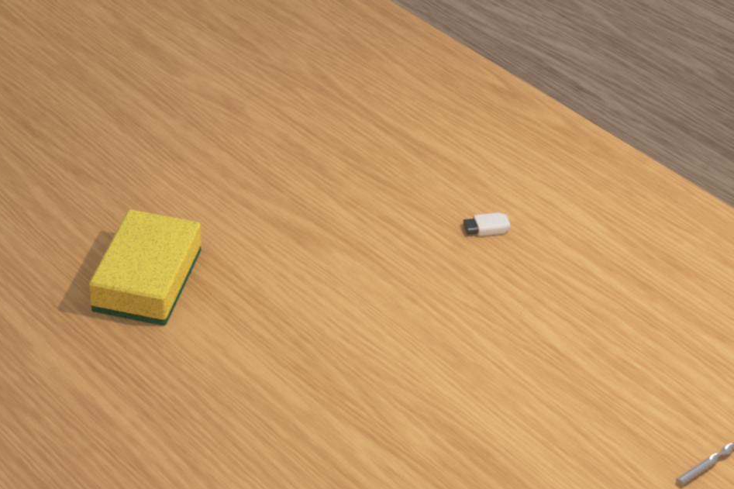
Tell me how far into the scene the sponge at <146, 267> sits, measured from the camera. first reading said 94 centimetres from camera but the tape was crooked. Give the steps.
Physical span ≈ 7.2 cm
Opposite edges: (107, 248), (184, 285)
Span in pixels = √((184 − 107)² + (285 − 248)²) = 85 px
Focal length ≈ 1660 px
Distance = focal length × physical span ÷ span in pixels = 1660 × 7.2 ÷ 85 = 140.6 cm
